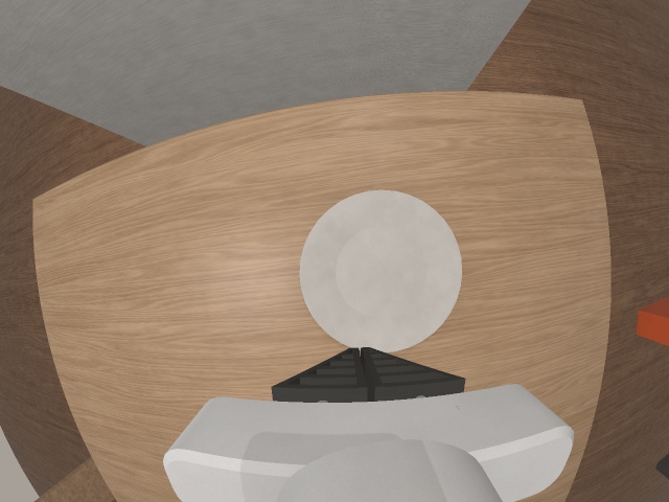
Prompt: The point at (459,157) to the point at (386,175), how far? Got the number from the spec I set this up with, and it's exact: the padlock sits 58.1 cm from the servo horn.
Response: 10.8 cm.

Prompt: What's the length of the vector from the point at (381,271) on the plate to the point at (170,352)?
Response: 35.3 cm.

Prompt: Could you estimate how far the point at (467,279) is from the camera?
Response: 37.4 cm.

